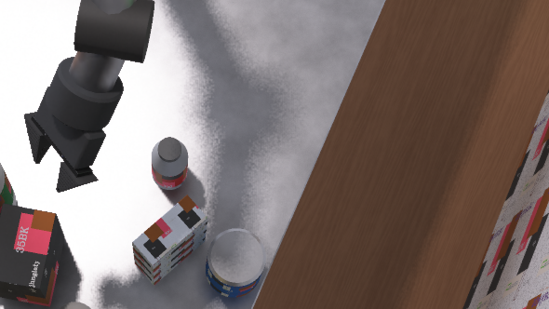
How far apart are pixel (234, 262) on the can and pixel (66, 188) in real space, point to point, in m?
Taking depth into account, pixel (234, 262) on the can and pixel (66, 188) are 0.34 meters apart.

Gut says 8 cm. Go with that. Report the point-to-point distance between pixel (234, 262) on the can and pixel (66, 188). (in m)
As the crow flies, pixel (234, 262) on the can to pixel (66, 188) is 0.34 meters.

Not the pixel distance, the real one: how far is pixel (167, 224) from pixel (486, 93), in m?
The 3D distance between pixel (167, 224) and pixel (486, 93) comes to 1.07 meters.

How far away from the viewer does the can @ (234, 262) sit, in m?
The depth at the can @ (234, 262) is 1.88 meters.

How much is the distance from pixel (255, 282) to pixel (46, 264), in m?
Measured in 3D, the distance from pixel (255, 282) to pixel (46, 264) is 0.27 meters.

